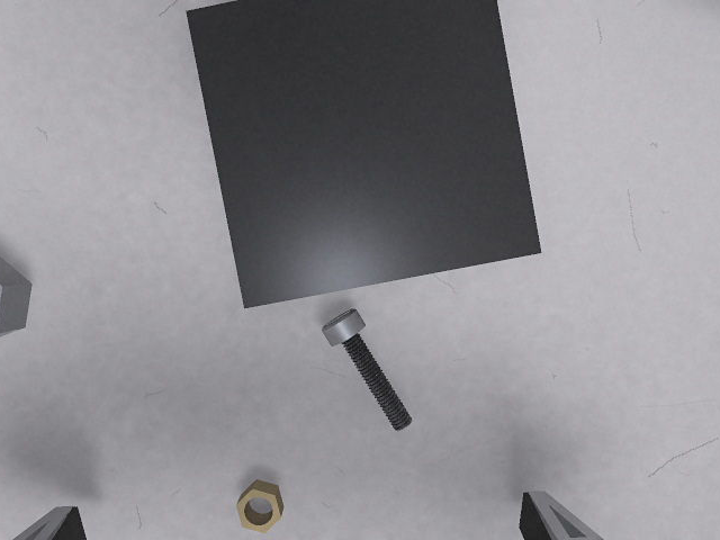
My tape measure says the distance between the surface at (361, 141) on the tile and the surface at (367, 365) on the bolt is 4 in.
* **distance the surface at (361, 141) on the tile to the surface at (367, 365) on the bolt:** 4 in
